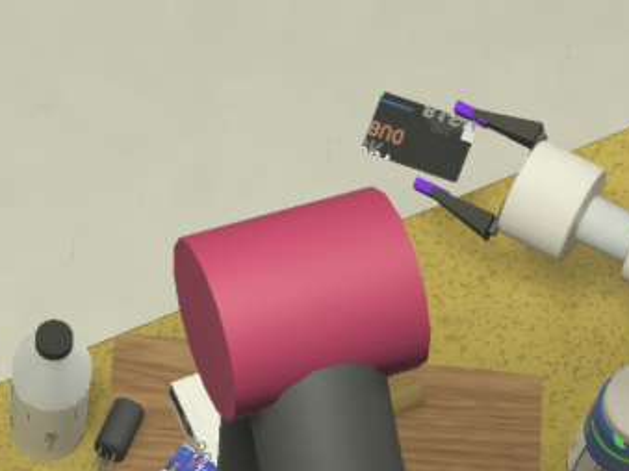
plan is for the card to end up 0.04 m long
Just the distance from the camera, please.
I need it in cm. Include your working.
Actual span: about 8.4 cm
Opposite edges: (372, 121), (467, 152)
Span in pixels = sqrt((467 - 372)^2 + (152 - 121)^2) = 100 px
Focal length: about 2810 px
Depth = focal length * actual span / span in pixels = 2810 * 8.4 / 100 = 236.0 cm
